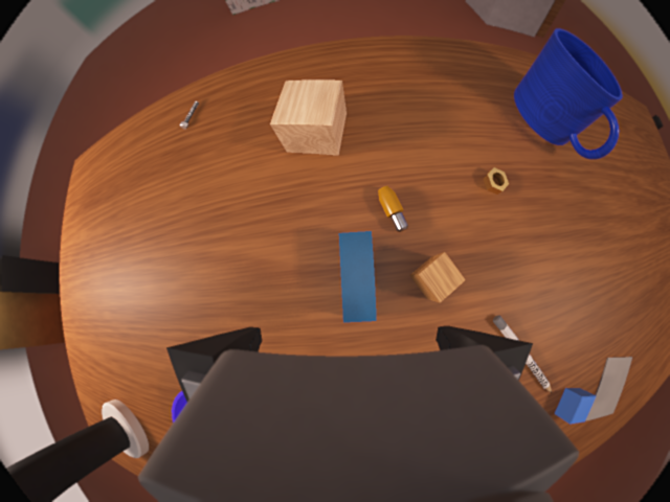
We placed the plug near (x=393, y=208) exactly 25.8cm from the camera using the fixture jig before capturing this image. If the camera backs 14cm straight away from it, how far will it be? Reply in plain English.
That would be 39.8cm.

